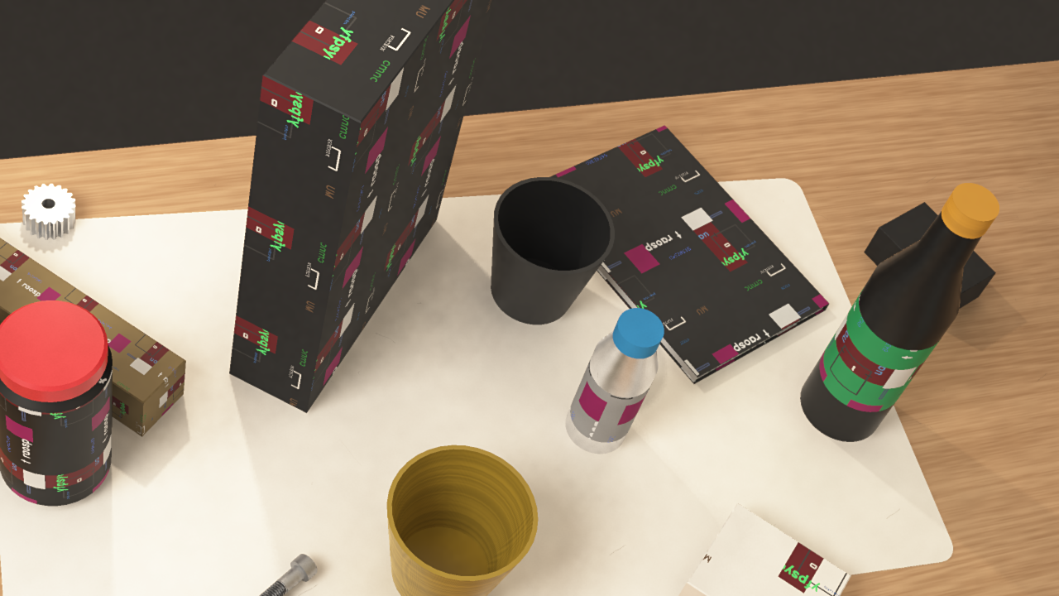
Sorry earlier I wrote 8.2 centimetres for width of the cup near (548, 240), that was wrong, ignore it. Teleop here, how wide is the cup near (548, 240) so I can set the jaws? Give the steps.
Depth ~ 111.1 cm
Opposite edges: (492, 248), (608, 253)
Apparent size = sqrt((608 - 492)**2 + (253 - 248)**2) = 116 px
Focal length ~ 1630 px
Physical size = depth * apparent size / focal length = 111.1 * 116 / 1630 = 7.9 cm
